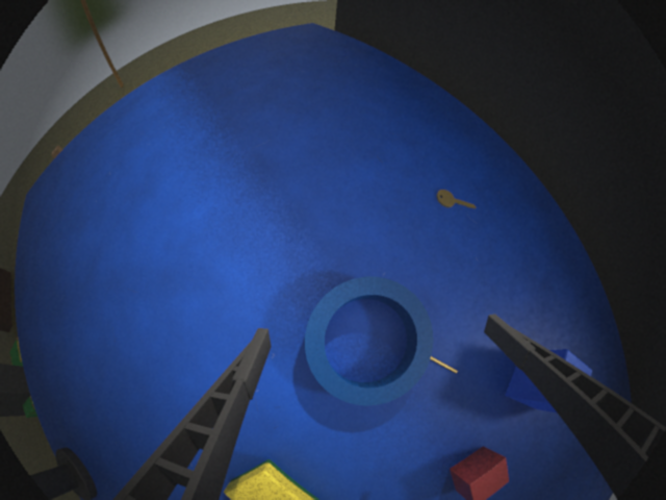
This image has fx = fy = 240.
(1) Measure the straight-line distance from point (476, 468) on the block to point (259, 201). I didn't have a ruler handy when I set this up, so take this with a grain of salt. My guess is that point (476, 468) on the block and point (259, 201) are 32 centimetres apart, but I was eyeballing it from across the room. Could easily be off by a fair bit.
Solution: around 35.8 centimetres
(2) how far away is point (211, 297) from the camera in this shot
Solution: around 19.8 centimetres
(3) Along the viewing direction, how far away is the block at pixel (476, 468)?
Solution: around 12.6 centimetres
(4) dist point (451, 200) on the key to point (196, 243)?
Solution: around 28.9 centimetres
